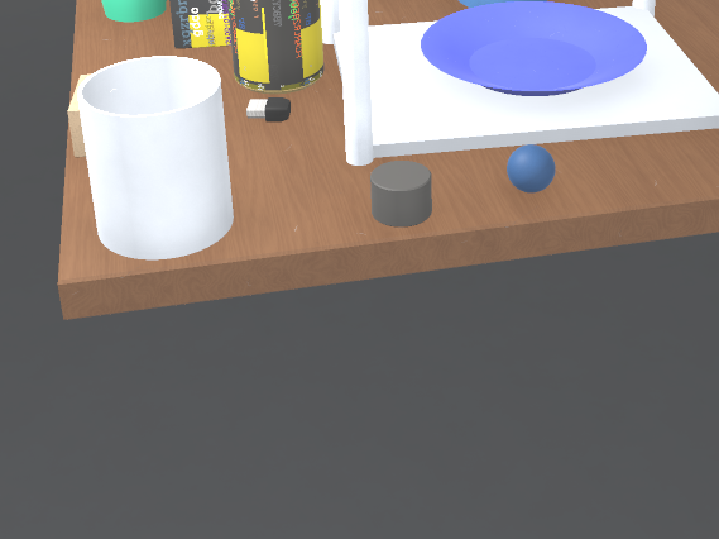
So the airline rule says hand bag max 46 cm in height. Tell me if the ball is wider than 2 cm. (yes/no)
Yes
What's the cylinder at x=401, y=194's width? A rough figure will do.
4 cm
